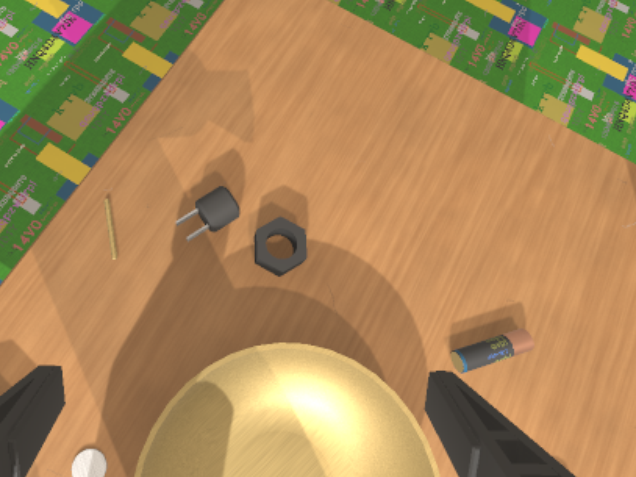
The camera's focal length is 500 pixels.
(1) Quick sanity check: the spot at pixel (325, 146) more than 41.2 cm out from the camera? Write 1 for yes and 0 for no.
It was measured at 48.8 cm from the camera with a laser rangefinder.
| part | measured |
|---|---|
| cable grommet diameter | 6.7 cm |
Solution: 1.
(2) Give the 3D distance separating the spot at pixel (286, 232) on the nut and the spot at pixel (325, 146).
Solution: 10.3 cm.
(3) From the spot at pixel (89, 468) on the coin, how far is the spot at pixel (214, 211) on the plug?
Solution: 21.9 cm.
